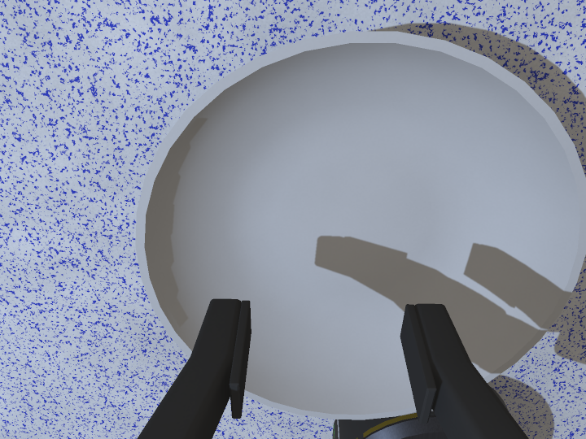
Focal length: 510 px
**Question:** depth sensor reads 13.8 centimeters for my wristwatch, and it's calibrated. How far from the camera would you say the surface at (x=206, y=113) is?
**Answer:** Seen from the camera, the surface at (x=206, y=113) lies at a depth of 15 centimeters.

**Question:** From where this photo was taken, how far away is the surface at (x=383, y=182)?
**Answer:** In camera coordinates, the surface at (x=383, y=182) has a depth of 18.4 centimeters.

